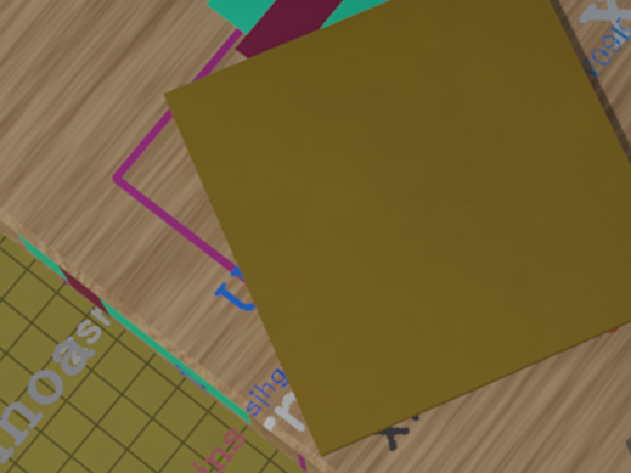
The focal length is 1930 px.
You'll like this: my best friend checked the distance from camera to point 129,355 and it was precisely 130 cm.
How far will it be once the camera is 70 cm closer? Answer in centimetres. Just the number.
60
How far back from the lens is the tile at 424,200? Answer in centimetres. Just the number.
53.7
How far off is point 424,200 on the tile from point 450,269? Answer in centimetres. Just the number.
2.1
